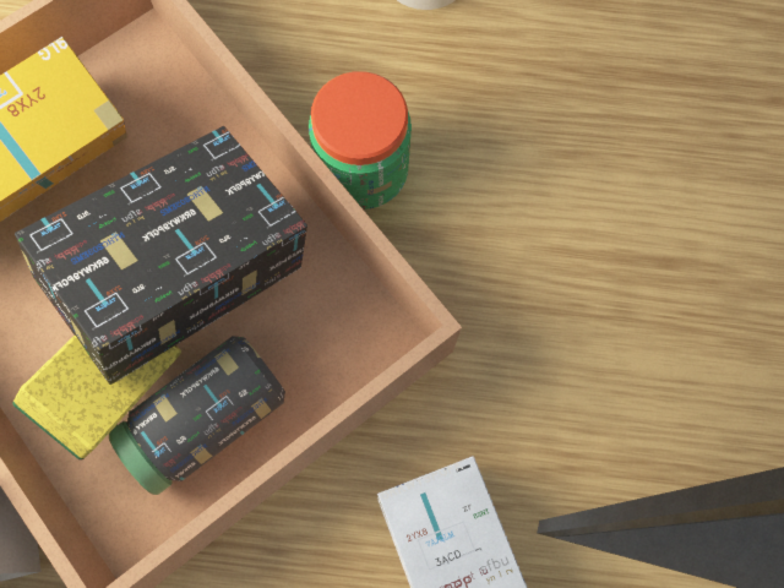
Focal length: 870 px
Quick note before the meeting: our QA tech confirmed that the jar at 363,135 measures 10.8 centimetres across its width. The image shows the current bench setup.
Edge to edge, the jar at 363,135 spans 10.8 centimetres.
